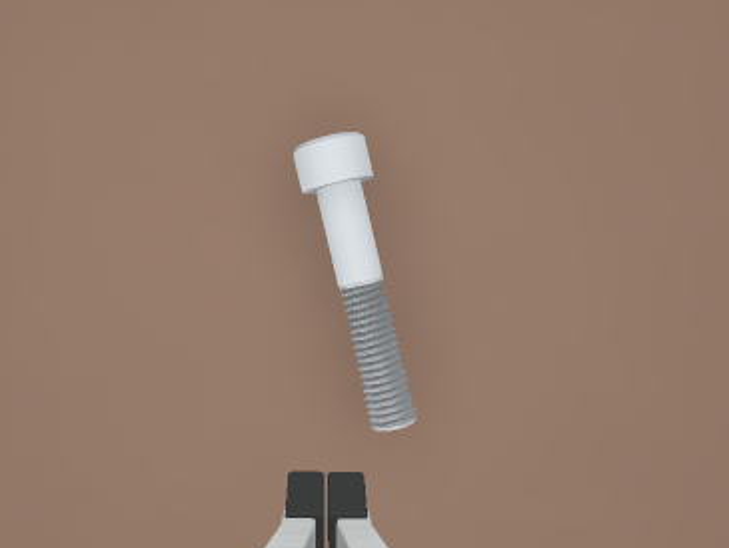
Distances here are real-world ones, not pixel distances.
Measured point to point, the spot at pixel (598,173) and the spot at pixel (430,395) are 124 millimetres apart.
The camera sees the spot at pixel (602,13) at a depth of 306 millimetres.
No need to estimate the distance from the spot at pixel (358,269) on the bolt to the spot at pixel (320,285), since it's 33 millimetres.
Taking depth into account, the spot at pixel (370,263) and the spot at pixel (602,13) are 167 millimetres apart.
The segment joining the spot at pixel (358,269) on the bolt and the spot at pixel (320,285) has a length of 33 millimetres.
